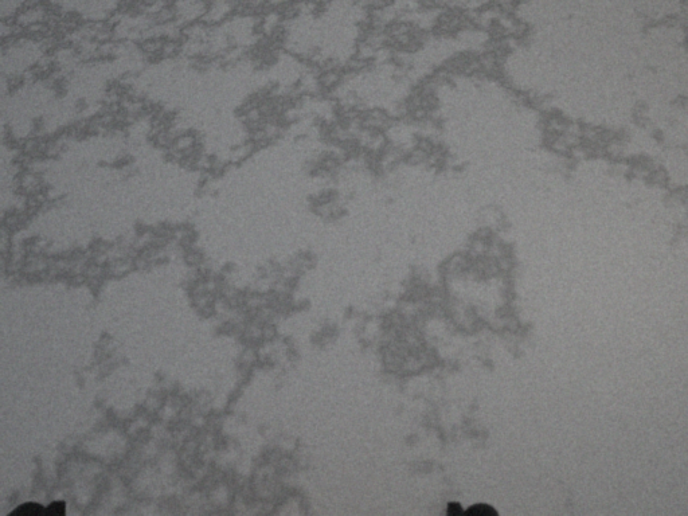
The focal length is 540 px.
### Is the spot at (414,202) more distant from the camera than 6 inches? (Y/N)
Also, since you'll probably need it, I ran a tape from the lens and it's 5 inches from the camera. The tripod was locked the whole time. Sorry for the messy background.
N.

